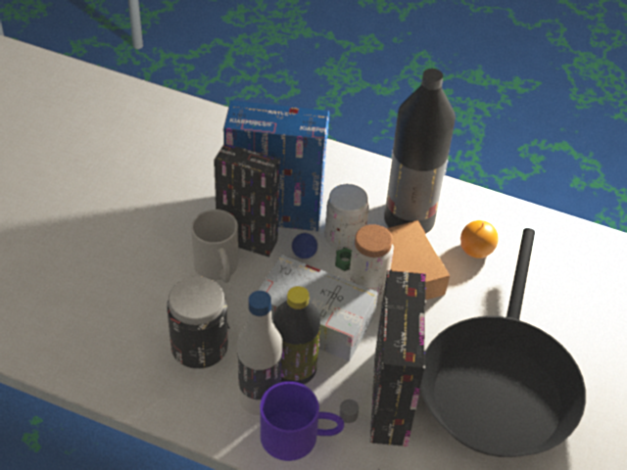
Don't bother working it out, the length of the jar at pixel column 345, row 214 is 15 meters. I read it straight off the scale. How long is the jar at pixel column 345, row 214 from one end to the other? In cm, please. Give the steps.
15 meters can't be right, so I'll go by the picture.
Depth ~ 168.8 cm
Opposite edges: (344, 247), (349, 183)
Apparent span = sqrt((349 - 344)**2 + (247 - 183)**2) = 64 px
Focal length ~ 1050 px
Actual span = depth * apparent span / focal length = 168.8 * 64 / 1050 = 10.3 cm
